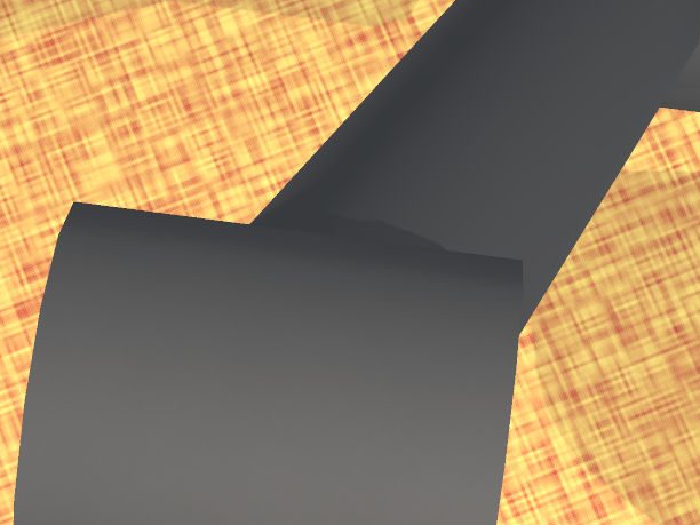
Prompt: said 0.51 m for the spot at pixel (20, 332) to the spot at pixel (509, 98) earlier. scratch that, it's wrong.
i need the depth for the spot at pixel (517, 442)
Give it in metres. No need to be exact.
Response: ~0.79 m

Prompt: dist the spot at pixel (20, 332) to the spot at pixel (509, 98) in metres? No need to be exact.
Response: ~0.33 m

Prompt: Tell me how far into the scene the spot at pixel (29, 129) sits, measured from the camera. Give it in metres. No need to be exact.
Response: ~0.82 m

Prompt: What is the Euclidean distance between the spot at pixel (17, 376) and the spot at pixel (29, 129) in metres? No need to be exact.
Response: ~0.08 m

